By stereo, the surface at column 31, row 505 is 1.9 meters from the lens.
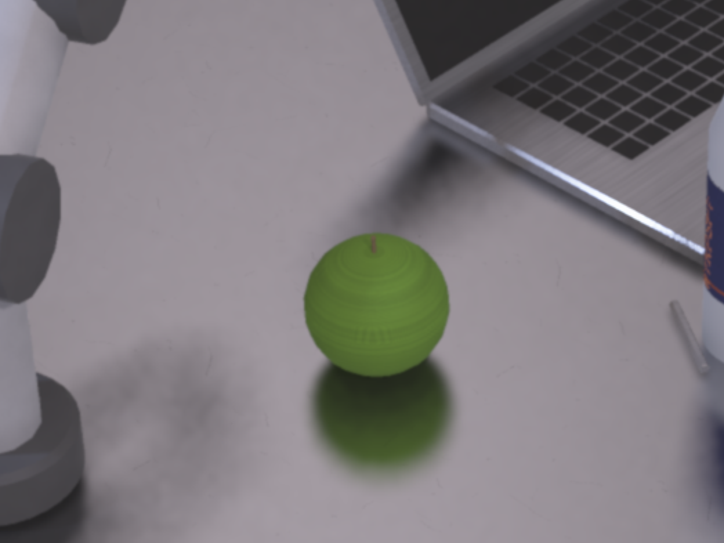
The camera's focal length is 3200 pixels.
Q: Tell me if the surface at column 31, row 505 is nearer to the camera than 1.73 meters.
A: no
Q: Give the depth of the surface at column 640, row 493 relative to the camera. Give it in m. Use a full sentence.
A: In camera coordinates, the surface at column 640, row 493 has a depth of 1.91 meters.
